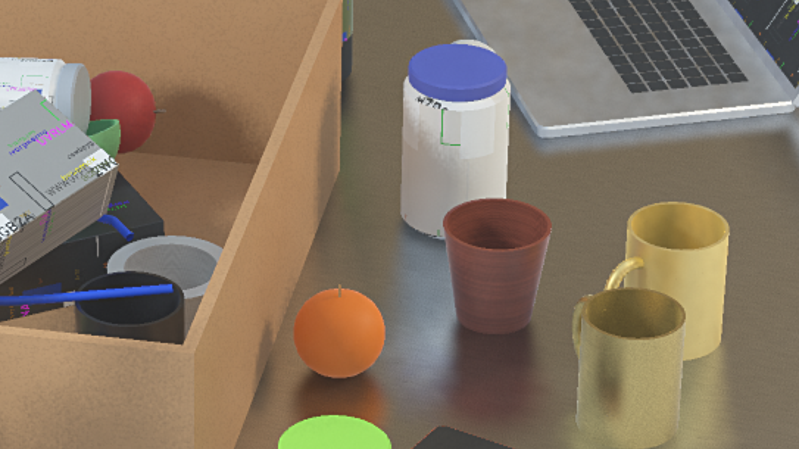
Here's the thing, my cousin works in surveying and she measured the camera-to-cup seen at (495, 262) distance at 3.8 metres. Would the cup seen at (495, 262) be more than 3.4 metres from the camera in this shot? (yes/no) yes
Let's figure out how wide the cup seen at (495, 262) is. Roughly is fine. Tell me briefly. 0.1 metres
